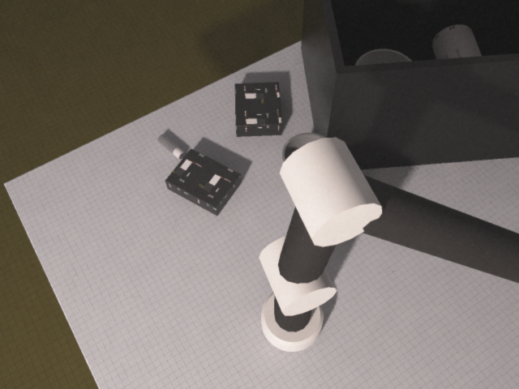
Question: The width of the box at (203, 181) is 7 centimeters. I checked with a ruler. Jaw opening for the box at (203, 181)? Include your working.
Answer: True size ≈ 7.0 cm (given)
So the width is 7.0 cm.
